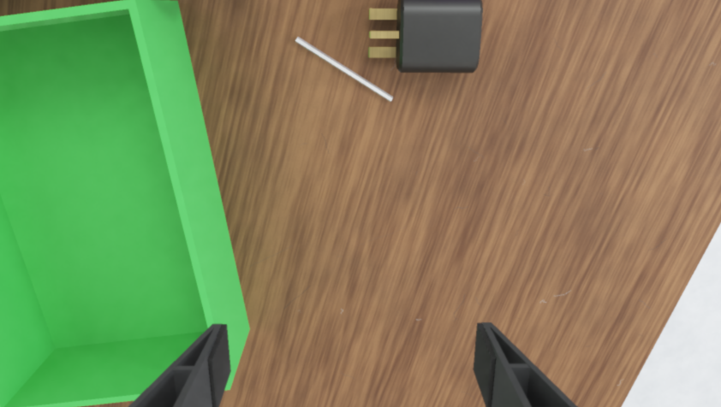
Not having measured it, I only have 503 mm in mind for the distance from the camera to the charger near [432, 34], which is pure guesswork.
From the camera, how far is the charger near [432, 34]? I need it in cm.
31.1 centimeters

